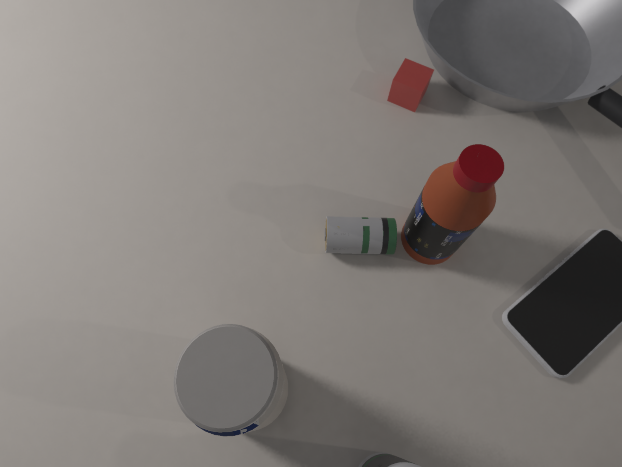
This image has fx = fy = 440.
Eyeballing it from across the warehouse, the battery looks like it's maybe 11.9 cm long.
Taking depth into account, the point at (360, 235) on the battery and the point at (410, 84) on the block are 17.3 cm apart.
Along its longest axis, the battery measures 6.2 cm.
